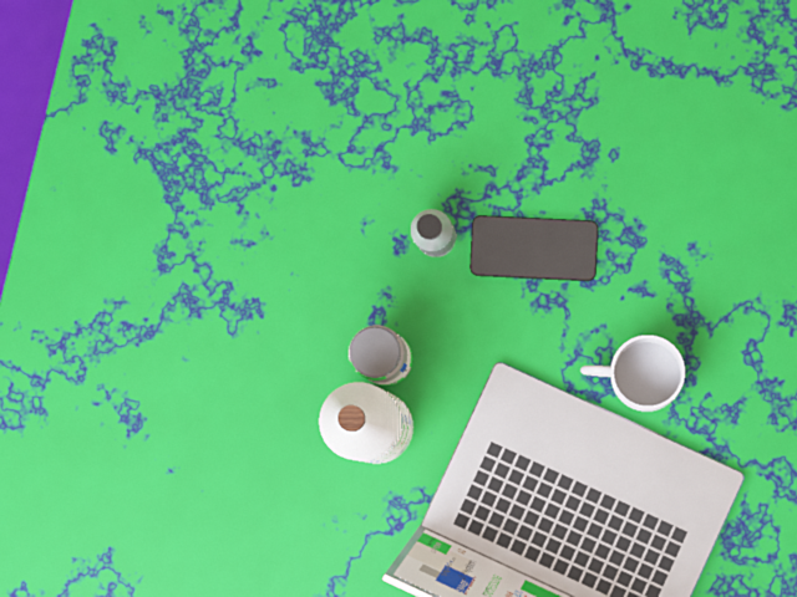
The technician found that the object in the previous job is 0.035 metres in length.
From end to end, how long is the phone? around 0.16 metres
